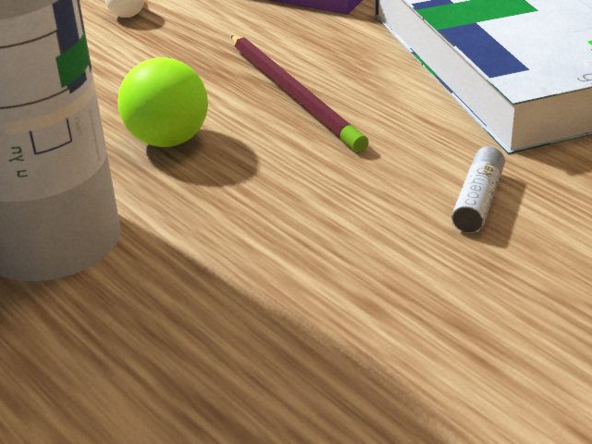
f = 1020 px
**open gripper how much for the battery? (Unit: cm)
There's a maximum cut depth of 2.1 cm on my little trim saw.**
1.4 centimeters

